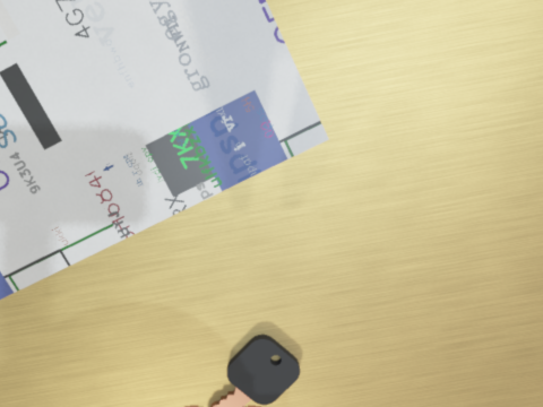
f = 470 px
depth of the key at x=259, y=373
17 centimeters.
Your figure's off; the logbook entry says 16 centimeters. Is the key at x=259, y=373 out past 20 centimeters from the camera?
No.
